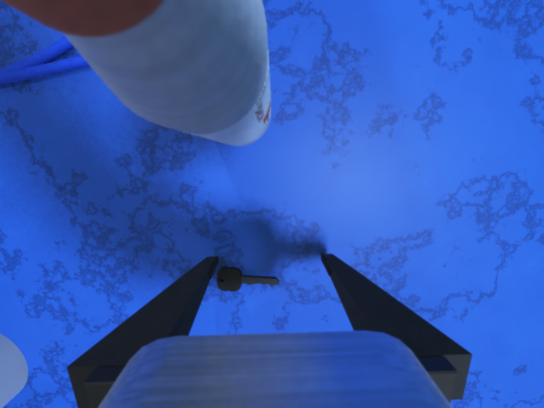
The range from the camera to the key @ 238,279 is 7.1 inches.
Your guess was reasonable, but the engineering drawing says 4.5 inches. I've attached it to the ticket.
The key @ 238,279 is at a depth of 4.5 inches.
